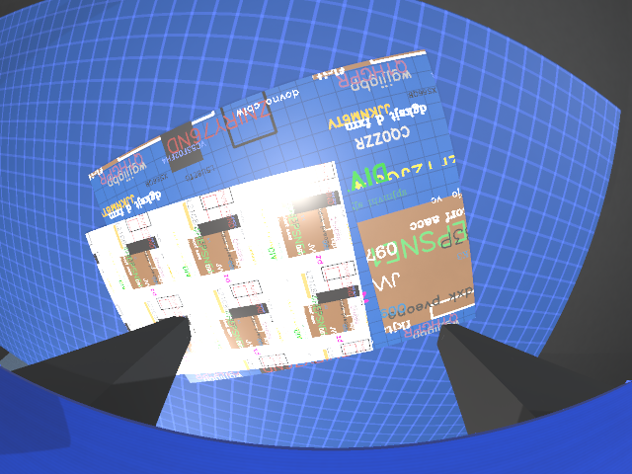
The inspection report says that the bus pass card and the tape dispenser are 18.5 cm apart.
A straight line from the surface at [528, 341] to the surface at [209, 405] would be 44.6 cm long.
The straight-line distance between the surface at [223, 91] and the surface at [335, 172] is 12.7 cm.
